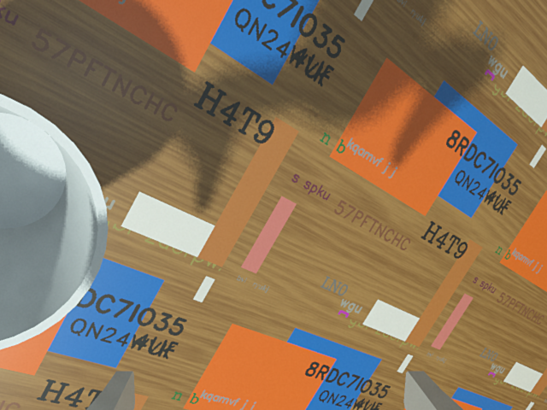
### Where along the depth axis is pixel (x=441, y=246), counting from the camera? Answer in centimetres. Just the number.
29.7

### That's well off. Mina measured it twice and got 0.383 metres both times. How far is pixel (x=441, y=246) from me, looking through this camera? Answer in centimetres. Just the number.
38.3

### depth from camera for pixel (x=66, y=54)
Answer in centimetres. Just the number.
22.7

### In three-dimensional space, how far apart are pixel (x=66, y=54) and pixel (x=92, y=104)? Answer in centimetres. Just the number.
2.9

